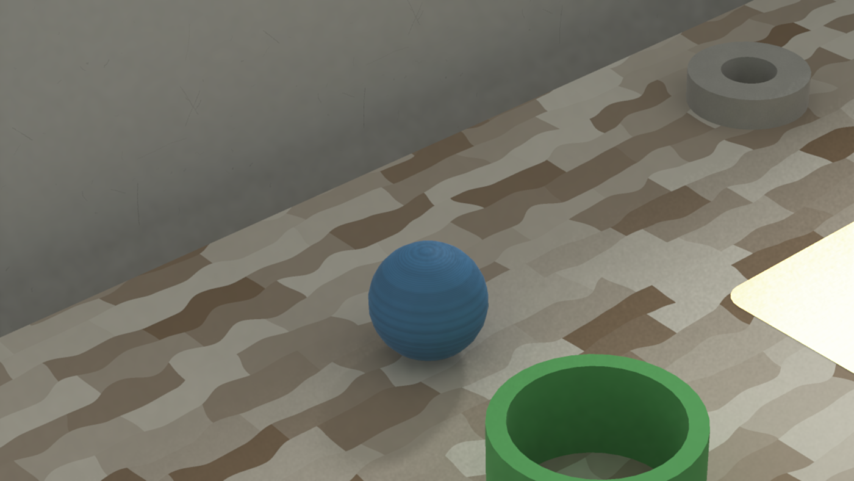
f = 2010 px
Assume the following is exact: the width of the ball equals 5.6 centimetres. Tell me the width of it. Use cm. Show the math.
Physical span = 5.6 cm (from the question)
There's nothing to calculate: the width is 5.6 cm.
